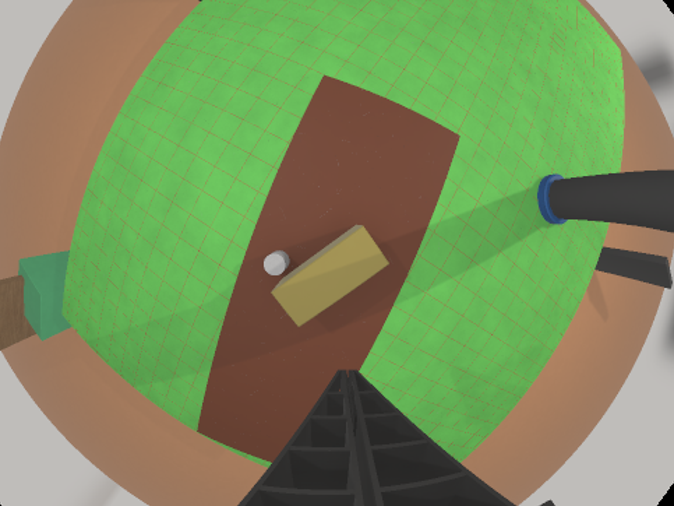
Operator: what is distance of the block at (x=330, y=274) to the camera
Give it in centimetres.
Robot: 28.3 cm
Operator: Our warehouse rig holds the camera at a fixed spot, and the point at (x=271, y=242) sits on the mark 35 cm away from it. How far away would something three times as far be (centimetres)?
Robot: 105 cm
